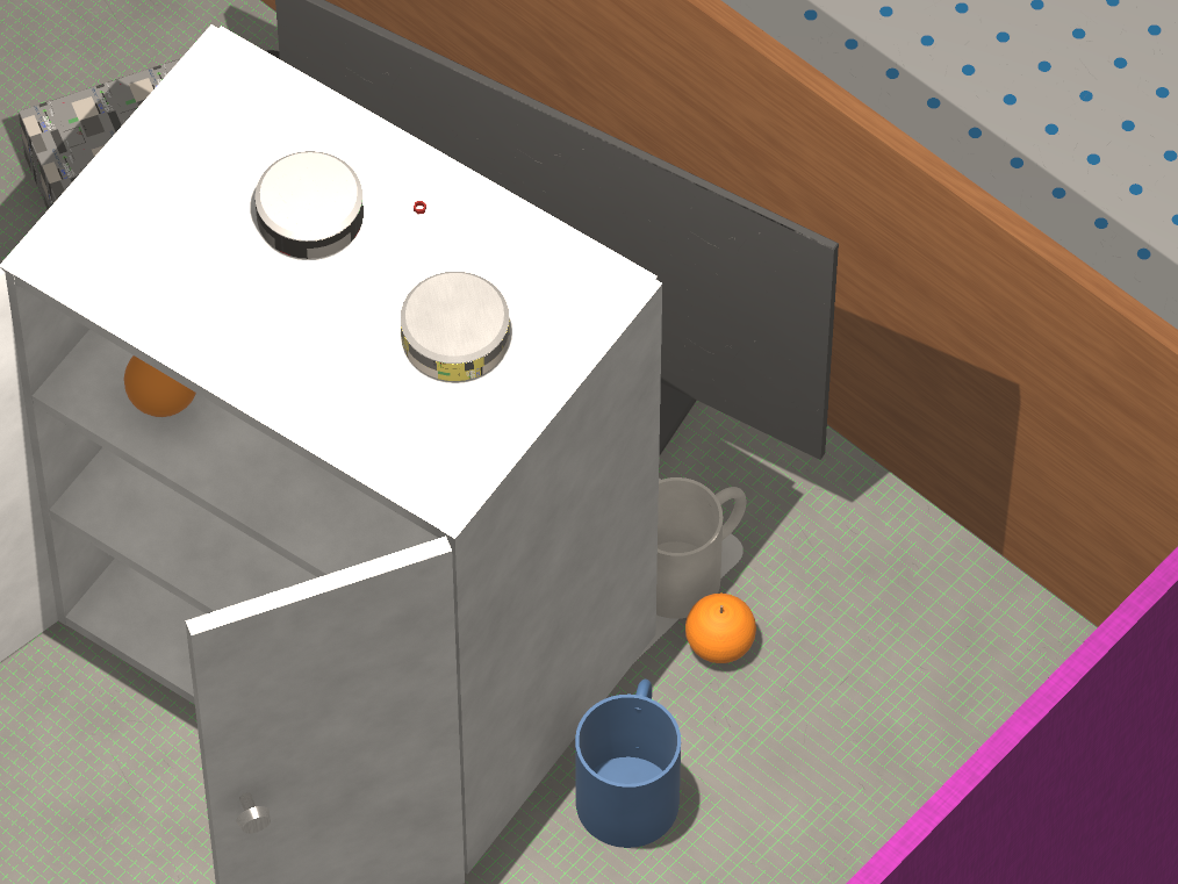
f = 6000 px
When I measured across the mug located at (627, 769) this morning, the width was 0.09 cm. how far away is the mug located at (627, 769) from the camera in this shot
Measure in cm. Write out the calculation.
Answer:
0.09 cm can't be right, so I'll go by the picture.
Real span ≈ 8.7 cm
Endpoints: (575, 763), (680, 763)
Span in pixels = 680 - 575 = 105 px
Depth = focal length × real span / span in pixels = 6000 × 8.7 / 105 = 497.1 cm
